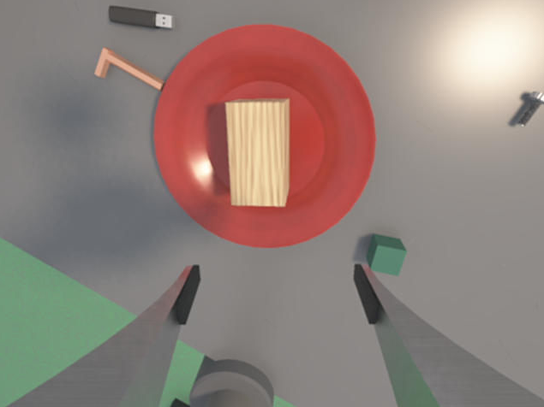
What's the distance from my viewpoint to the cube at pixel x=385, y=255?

~290 millimeters

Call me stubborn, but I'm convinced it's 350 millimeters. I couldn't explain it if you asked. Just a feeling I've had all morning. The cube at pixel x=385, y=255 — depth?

~290 millimeters

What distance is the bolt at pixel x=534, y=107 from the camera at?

~256 millimeters

